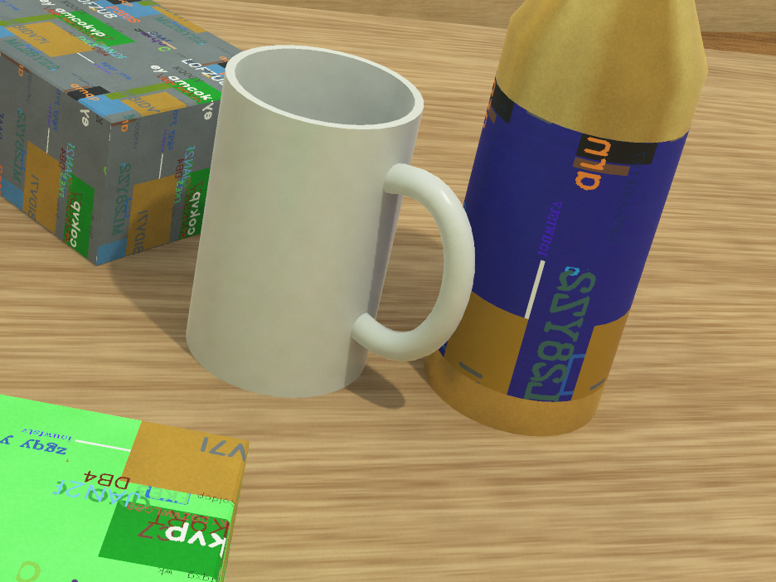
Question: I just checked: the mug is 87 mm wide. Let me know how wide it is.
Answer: 87 mm

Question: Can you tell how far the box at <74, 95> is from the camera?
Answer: roughly 463 mm

